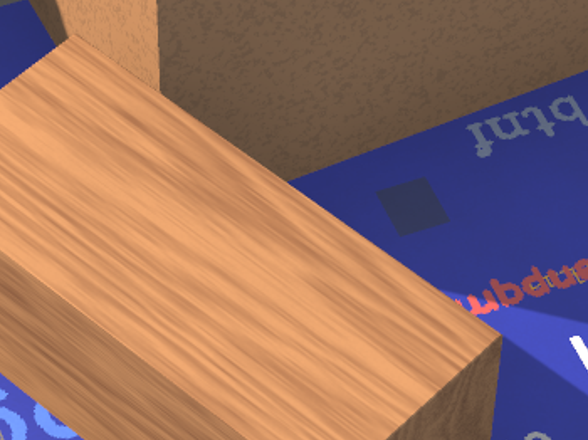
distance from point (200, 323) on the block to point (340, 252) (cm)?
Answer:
3.6
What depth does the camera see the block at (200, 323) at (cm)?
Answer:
58.8
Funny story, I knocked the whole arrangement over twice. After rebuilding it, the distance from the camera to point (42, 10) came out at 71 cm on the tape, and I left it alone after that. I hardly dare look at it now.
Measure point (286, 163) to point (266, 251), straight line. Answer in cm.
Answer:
7.7
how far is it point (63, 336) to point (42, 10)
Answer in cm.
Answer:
13.2
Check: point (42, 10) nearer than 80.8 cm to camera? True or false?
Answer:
True
